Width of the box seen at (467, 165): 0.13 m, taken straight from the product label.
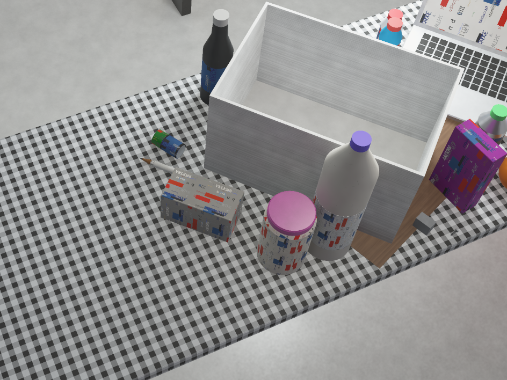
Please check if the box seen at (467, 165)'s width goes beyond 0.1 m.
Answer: yes
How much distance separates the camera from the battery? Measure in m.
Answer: 2.04
